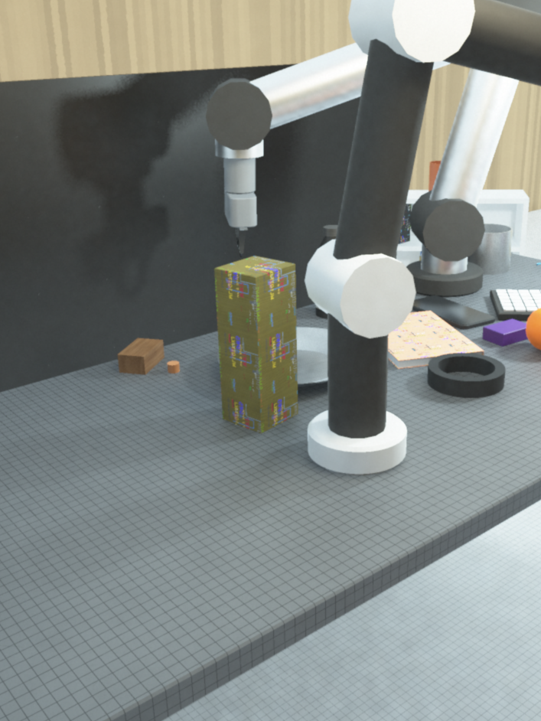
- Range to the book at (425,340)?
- About 123.3cm.
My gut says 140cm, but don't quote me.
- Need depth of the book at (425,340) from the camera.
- About 123.3cm.
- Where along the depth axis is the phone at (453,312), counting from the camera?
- About 136.8cm.
